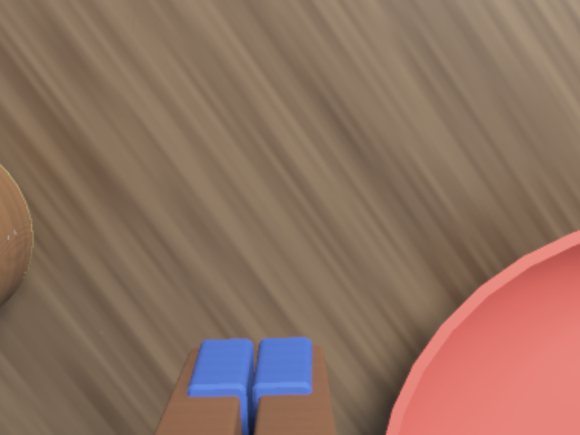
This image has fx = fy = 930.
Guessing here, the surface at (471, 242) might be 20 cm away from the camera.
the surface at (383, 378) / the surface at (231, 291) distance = 4.9 cm
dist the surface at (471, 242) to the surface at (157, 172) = 8.5 cm
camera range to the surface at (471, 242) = 24.6 cm
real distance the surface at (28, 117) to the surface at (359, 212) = 9 cm
